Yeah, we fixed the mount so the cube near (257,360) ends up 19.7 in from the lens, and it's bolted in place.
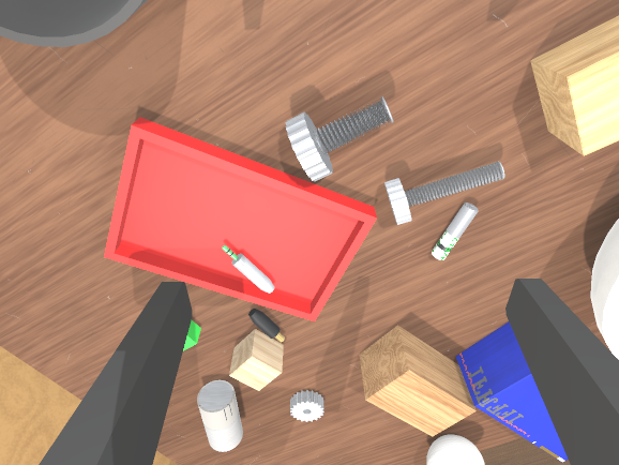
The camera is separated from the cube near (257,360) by 19.7 in.
